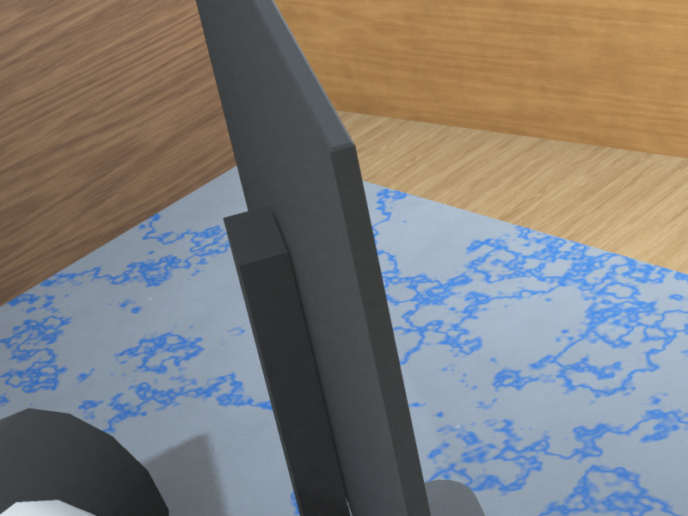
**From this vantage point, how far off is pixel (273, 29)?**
about 0.561 metres

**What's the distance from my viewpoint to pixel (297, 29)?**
about 3.365 metres

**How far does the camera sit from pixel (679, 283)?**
about 1.185 metres

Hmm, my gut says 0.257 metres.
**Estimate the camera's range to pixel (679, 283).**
about 1.185 metres

